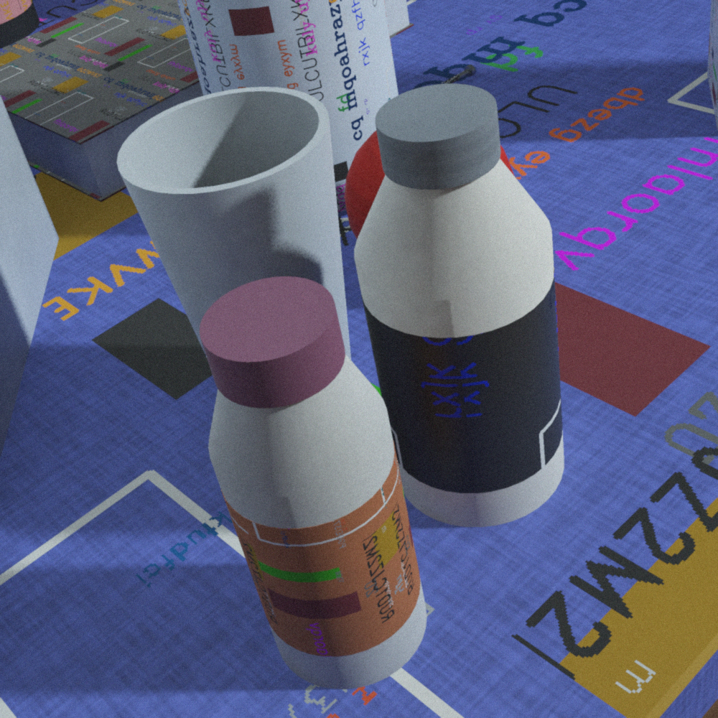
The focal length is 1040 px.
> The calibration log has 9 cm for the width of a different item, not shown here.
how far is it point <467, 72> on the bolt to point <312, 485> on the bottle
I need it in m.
0.369
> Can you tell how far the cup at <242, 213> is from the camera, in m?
0.295
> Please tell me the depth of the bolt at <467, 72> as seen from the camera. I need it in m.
0.546
